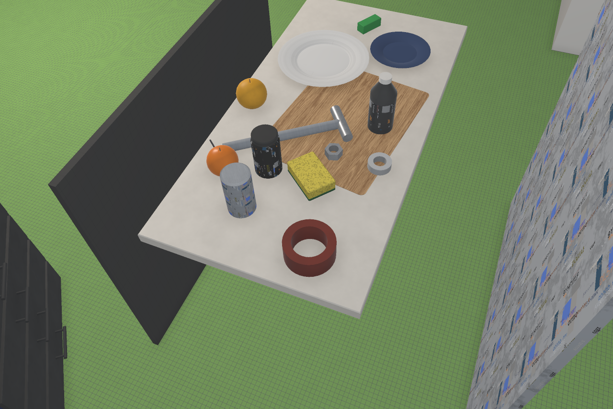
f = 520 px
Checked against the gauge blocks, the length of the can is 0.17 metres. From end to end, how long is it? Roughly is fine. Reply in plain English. 0.17 metres, as you mentioned.
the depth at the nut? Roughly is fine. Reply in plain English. The camera is 1.7 metres from the nut.
